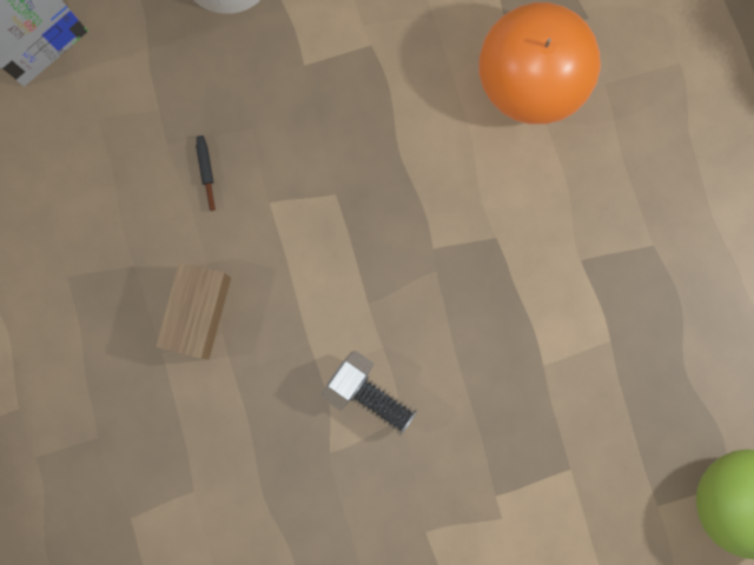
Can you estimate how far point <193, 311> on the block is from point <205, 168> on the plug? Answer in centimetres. Looks like 9.5 cm.
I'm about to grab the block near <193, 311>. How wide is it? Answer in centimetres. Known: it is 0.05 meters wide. I'll go with the given 5 cm.
